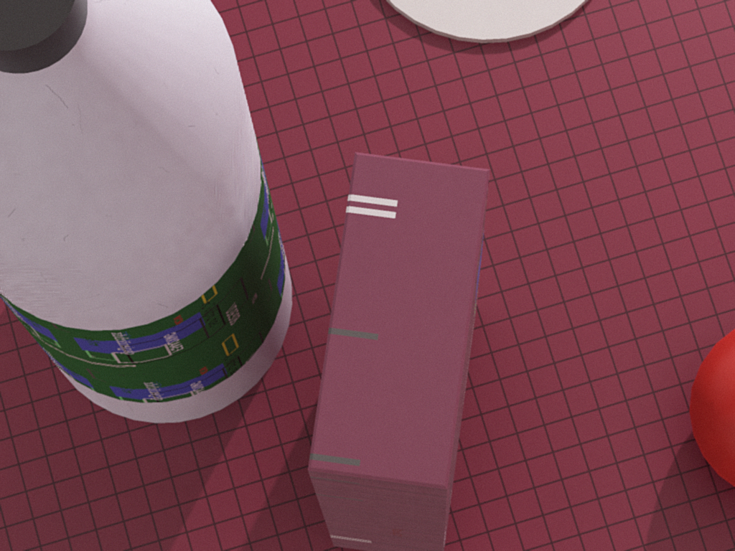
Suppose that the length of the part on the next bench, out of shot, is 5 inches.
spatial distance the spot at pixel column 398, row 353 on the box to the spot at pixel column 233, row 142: 3.1 inches
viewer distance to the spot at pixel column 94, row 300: 23.9 inches
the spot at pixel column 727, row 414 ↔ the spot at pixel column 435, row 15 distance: 7.2 inches
